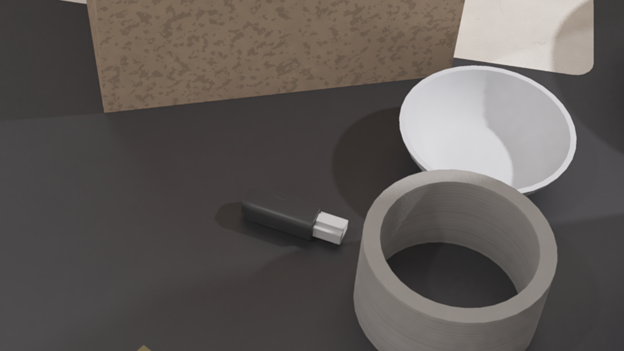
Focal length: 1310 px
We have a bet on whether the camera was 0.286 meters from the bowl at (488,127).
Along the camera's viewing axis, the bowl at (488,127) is 0.73 meters out.
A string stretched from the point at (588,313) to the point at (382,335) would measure 0.11 meters.
